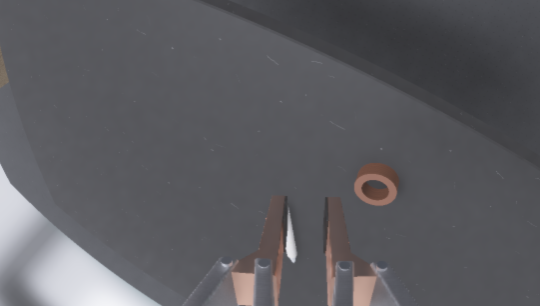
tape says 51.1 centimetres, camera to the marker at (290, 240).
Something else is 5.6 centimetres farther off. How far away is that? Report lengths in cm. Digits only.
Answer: 56.7
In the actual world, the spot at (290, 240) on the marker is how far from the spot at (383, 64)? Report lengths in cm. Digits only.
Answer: 72.9
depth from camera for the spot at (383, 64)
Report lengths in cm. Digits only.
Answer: 101.3
